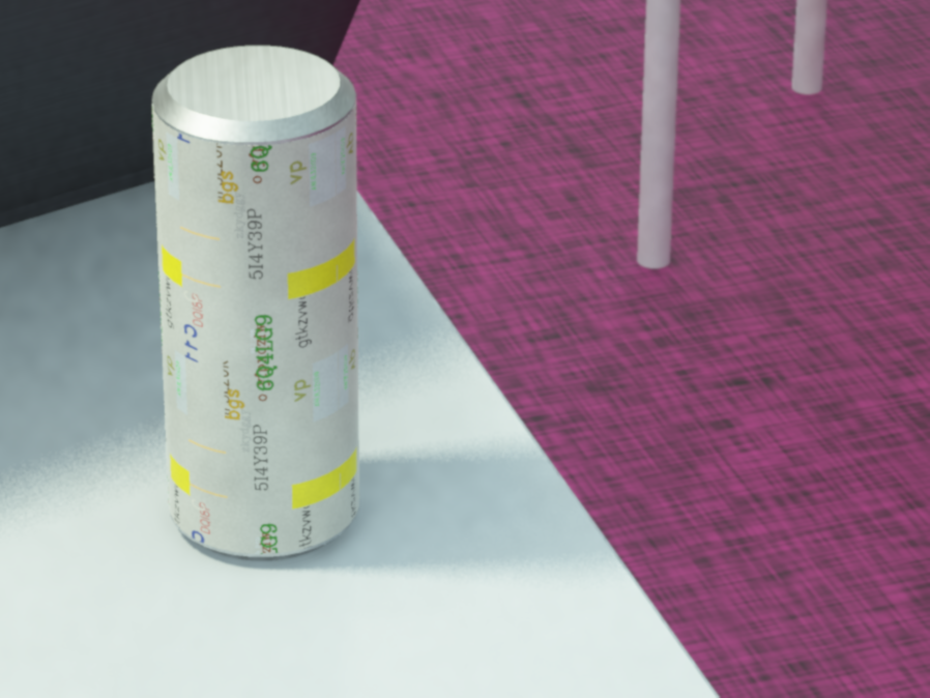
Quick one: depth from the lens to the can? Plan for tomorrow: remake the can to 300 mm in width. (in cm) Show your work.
Physical size ≈ 5.2 cm
Edges: (161, 304), (357, 302)
Apparent size = √((357 - 161)² + (304 - 302)²) = 196 px
Focal length ≈ 3410 px
Distance = focal length × physical size / apparent size = 3410 × 5.2 / 196 = 90.5 cm
